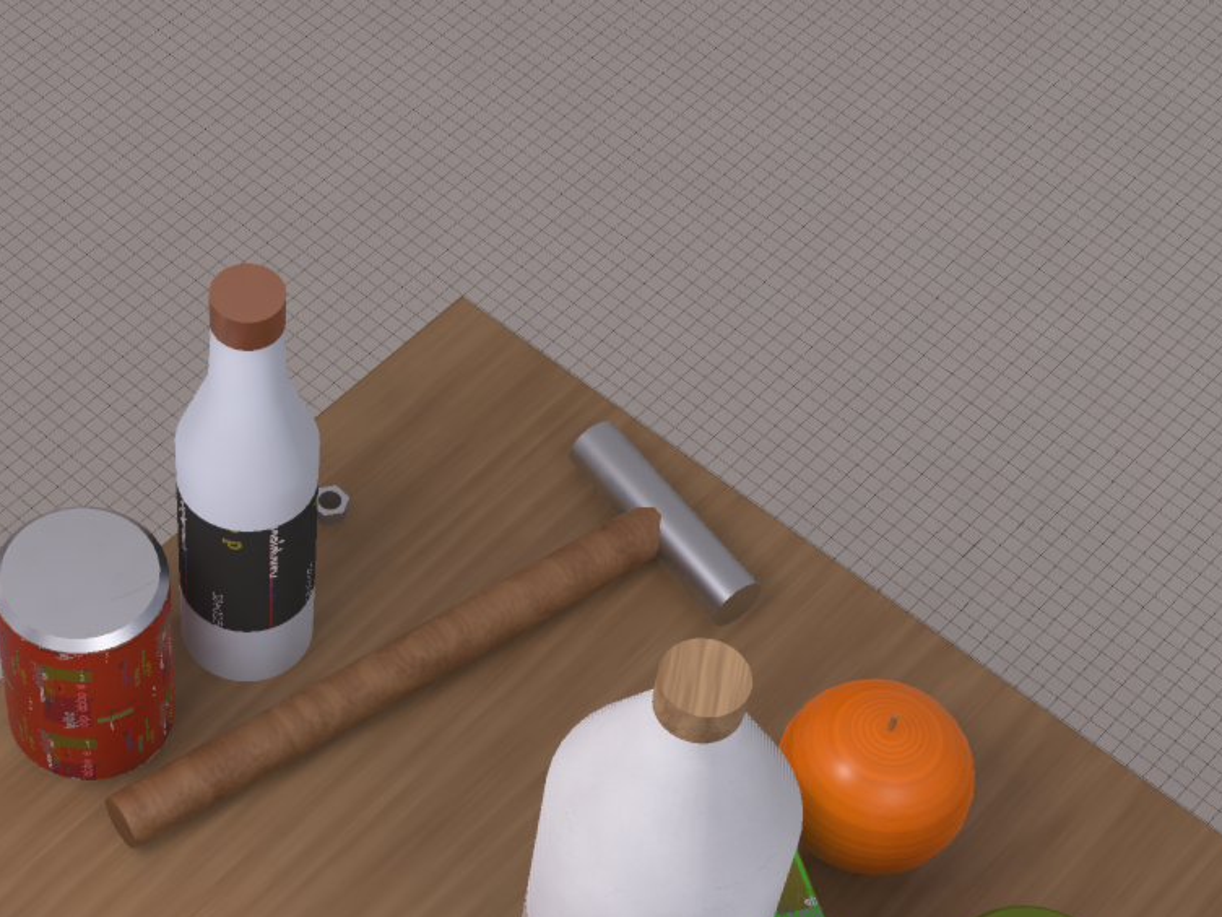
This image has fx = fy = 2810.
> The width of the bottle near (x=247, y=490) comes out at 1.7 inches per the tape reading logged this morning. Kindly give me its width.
1.7 inches
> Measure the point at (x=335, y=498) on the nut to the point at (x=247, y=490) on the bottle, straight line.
roughly 5.1 inches
